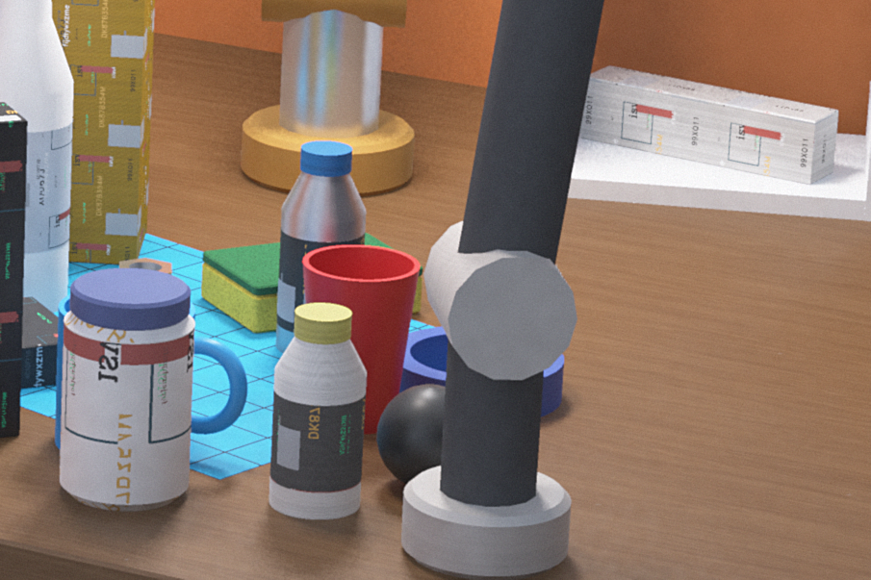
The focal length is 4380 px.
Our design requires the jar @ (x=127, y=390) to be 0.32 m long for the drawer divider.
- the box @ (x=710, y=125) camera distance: 2.93 m
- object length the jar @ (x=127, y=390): 0.13 m
